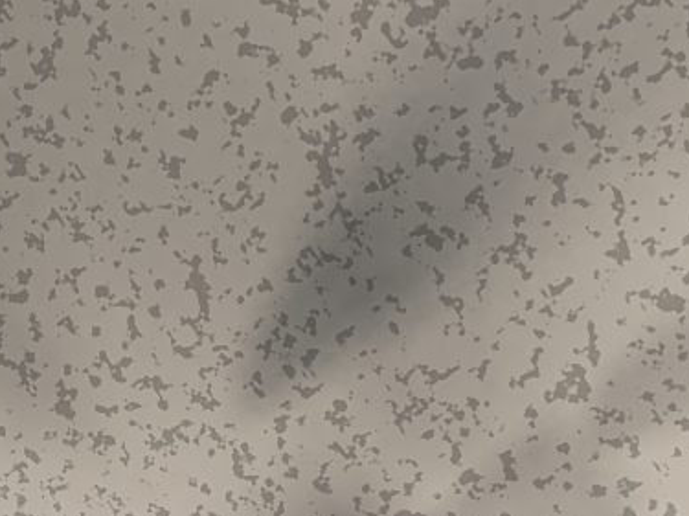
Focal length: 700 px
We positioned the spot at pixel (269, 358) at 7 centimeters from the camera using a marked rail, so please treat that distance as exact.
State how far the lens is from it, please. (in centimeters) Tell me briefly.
In camera coordinates, the spot at pixel (269, 358) has a depth of 7 cm.

